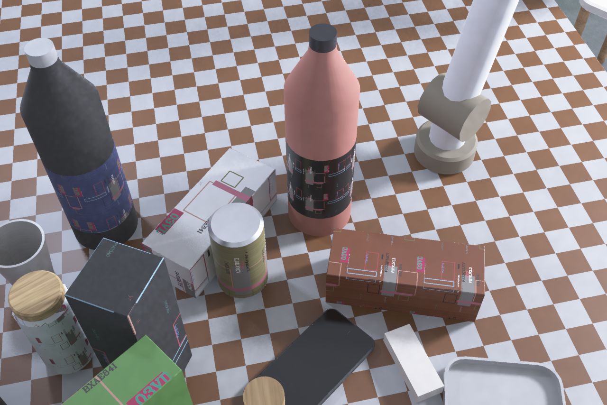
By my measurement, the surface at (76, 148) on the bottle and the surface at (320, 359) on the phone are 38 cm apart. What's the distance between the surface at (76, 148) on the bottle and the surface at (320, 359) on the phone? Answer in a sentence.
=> The straight-line distance between the surface at (76, 148) on the bottle and the surface at (320, 359) on the phone is 38 cm.
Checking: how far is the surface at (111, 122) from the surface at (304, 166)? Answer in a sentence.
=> The segment joining the surface at (111, 122) and the surface at (304, 166) has a length of 40.3 cm.
